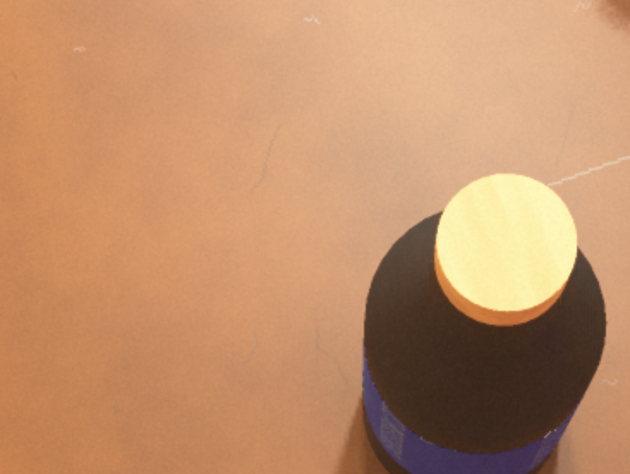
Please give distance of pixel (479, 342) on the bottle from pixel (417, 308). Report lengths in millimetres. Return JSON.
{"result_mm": 26}
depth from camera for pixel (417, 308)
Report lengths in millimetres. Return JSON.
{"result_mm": 623}
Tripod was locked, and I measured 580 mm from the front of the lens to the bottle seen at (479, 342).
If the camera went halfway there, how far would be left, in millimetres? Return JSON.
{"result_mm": 290}
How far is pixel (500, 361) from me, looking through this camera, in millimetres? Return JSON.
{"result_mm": 594}
